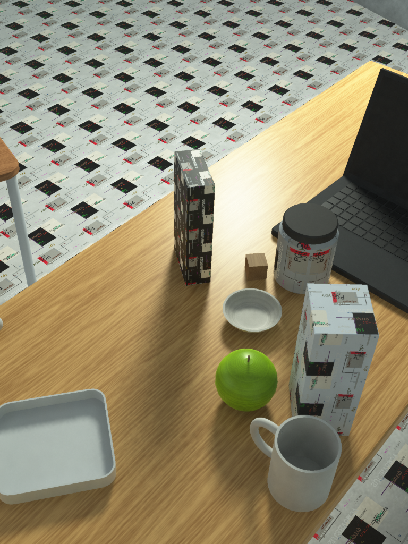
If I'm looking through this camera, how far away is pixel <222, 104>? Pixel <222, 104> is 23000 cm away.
About 288.5 cm, going by the photo. Is 23000 cm a typo?
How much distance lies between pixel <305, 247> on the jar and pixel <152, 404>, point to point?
29.4 cm
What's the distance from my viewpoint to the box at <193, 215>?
92.1 cm
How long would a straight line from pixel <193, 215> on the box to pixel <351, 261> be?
27.1 cm
